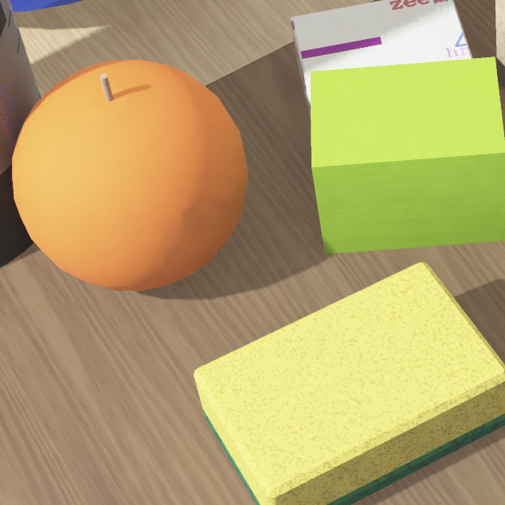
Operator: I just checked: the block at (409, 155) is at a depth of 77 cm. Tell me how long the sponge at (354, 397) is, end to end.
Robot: 12.4 cm.
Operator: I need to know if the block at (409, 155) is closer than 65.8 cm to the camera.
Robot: No.
